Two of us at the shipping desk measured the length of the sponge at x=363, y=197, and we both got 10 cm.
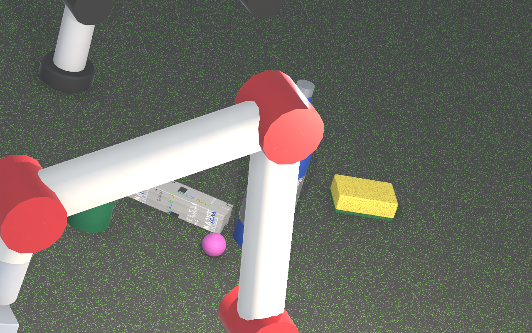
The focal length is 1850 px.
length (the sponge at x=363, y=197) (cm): 10
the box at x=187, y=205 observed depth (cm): 251
